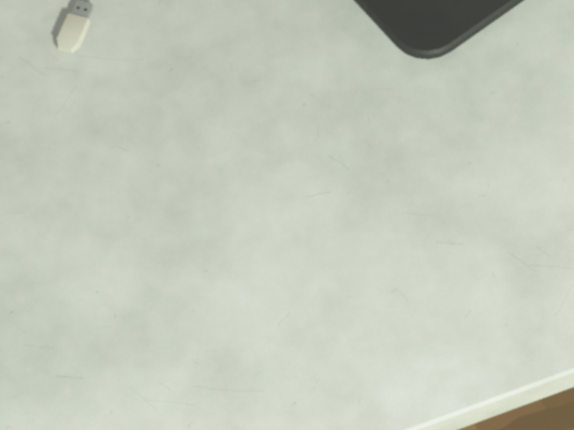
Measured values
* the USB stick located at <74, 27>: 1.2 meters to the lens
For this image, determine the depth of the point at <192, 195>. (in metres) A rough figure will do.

about 1.2 meters

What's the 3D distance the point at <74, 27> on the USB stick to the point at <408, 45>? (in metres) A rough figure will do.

about 0.2 meters

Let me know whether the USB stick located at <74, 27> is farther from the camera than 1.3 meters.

no

